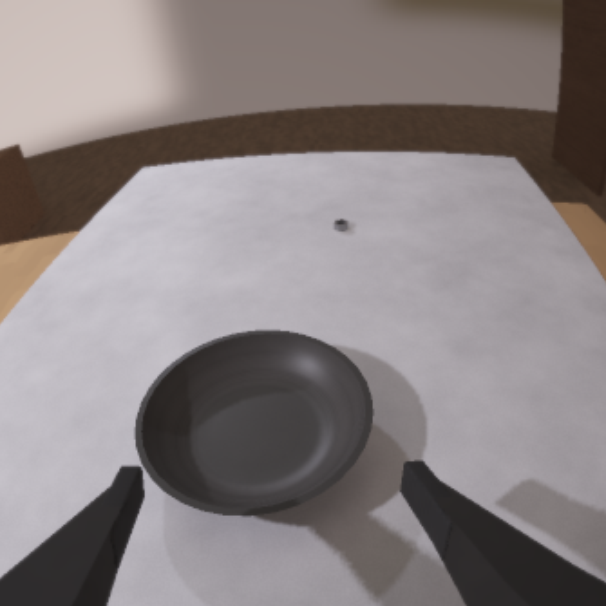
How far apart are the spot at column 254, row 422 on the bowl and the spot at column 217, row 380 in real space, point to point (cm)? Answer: 3 cm
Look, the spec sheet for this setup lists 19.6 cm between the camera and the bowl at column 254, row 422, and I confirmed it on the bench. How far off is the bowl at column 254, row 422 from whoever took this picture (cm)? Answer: Depth: 19.6 cm.
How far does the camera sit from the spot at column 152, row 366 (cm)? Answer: 23.5 cm from the camera.
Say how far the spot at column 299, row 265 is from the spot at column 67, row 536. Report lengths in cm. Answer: Straight line: 23.7 cm.
